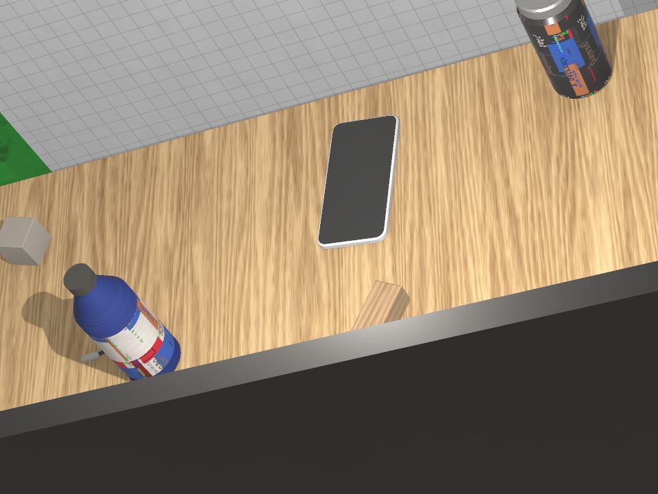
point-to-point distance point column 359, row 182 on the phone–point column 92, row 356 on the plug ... 33.4 cm
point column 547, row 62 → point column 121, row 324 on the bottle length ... 49.6 cm
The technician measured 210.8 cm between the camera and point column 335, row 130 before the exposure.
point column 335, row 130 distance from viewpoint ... 210.8 cm
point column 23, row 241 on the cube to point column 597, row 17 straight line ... 85.3 cm
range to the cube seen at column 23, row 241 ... 215.7 cm
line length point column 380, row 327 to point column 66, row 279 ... 80.2 cm
